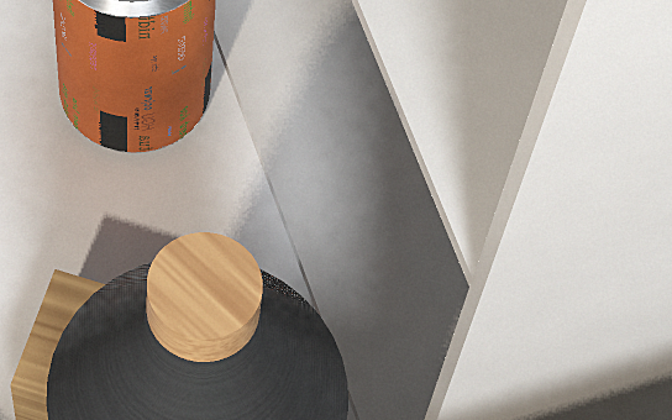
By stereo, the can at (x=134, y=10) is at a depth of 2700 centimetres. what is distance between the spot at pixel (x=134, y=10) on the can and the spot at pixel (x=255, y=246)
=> Estimated: 13.7 centimetres.
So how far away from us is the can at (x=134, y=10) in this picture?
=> 2700 centimetres can't be right. It looks like about 80.1 centimetres.
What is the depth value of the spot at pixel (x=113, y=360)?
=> Its depth is about 57.9 centimetres.
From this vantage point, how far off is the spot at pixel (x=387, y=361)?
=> That's 86.9 centimetres.
